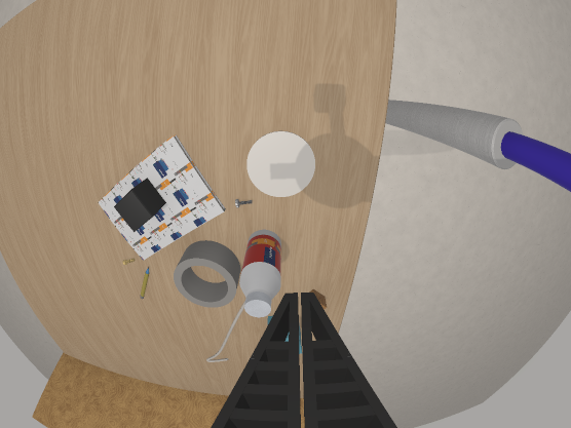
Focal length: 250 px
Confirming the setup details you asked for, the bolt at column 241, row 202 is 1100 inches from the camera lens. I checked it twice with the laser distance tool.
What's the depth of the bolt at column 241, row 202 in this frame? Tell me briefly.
About 13.6 inches, going by the photo. Is 1100 inches a typo?

